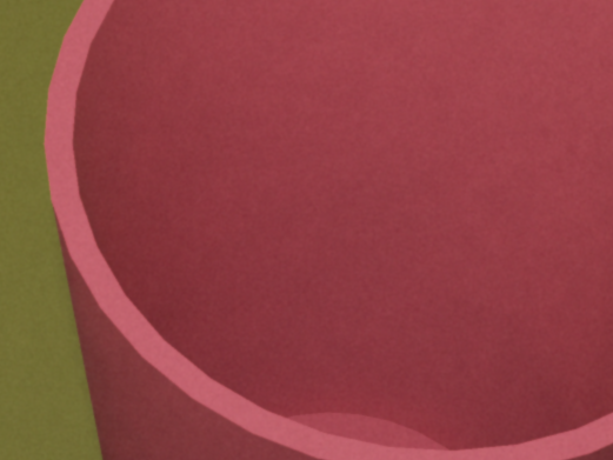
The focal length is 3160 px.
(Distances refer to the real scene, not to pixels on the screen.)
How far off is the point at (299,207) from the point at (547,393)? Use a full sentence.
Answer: A straight line from the point at (547,393) to the point at (299,207) would be 0.04 meters long.
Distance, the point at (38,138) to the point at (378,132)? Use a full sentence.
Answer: The distance from the point at (38,138) to the point at (378,132) is 0.09 meters.
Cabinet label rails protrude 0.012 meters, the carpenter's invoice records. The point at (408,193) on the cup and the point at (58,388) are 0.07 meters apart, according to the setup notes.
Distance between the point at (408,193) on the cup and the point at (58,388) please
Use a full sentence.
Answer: The Euclidean distance from the point at (408,193) on the cup to the point at (58,388) measures 0.07 meters.
